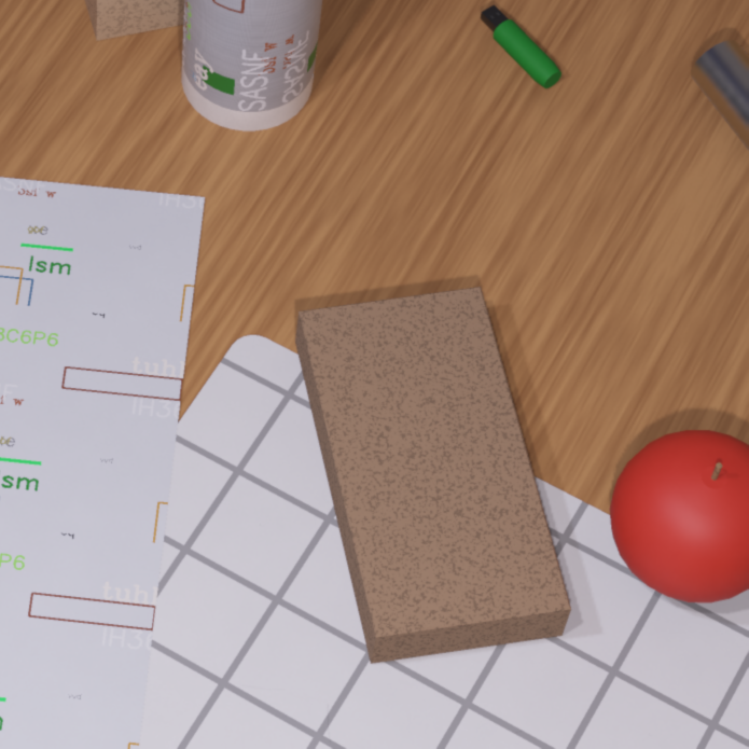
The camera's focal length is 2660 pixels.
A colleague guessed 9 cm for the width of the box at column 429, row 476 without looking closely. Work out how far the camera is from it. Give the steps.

True span ~ 8.5 cm
Endpoints: (332, 496), (526, 451)
Span in the image = sqrt((526 - 332)**2 + (496 - 451)**2) = 199 px
Depth = focal length * true span / span in the image = 2660 * 8.5 / 199 = 113.6 cm
